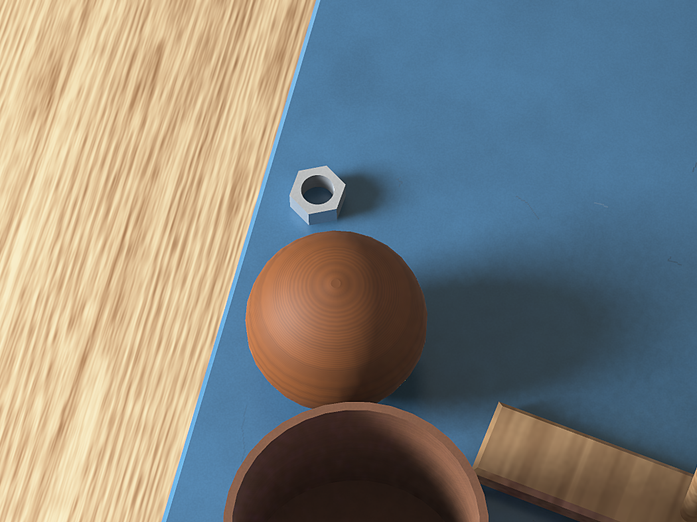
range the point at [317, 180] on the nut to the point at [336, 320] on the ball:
10 centimetres
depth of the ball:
82 centimetres
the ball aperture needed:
7 centimetres
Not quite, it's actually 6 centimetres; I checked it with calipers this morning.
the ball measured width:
6 centimetres
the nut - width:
2 centimetres
